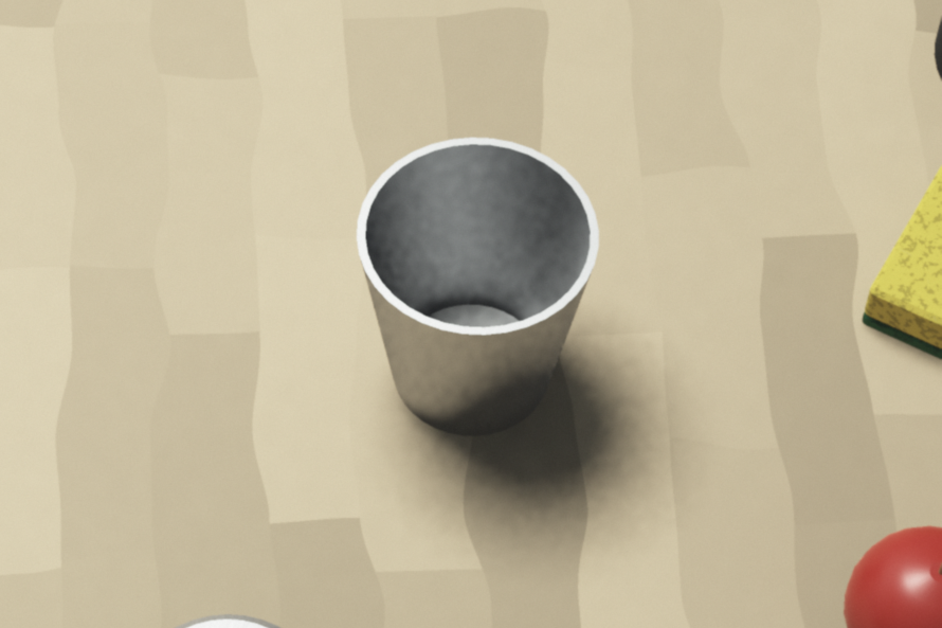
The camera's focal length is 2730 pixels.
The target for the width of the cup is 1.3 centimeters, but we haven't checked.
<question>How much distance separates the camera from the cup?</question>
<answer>108.5 centimeters</answer>
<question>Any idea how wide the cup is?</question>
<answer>8.5 centimeters</answer>
